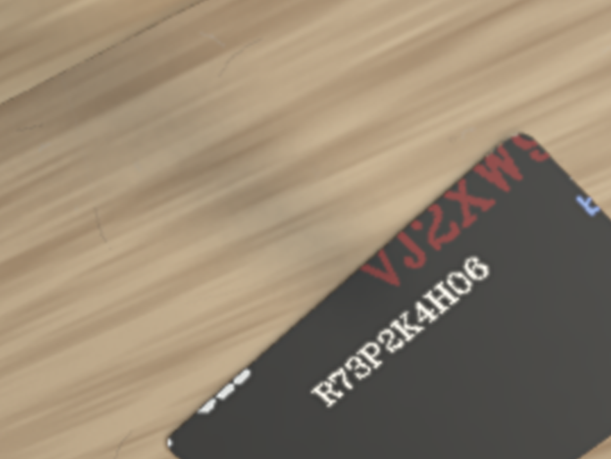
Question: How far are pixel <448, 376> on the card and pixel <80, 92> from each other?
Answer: Roughly 0.077 m

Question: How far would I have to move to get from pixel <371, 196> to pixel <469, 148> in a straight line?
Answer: Roughly 0.017 m

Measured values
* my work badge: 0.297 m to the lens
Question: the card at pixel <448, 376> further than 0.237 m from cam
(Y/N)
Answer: N

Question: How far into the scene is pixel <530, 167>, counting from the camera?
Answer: Roughly 0.16 m

